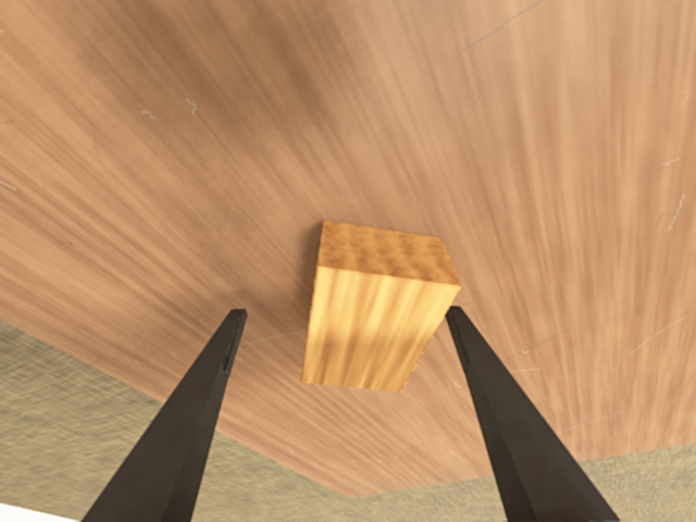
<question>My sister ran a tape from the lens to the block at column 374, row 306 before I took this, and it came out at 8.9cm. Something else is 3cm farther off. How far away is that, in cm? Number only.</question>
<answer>11.9</answer>
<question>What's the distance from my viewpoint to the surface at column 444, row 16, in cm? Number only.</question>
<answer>6.6</answer>
